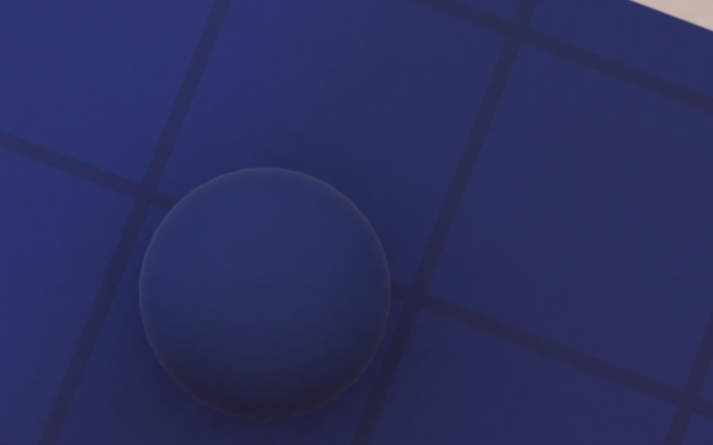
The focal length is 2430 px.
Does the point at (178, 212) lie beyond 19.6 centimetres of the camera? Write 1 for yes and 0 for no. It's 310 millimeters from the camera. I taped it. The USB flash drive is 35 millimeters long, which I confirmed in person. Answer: 1
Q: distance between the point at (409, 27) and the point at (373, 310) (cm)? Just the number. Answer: 4.9
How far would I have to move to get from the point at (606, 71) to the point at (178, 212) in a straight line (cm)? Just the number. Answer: 6.7
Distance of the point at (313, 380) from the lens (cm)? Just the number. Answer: 30.5
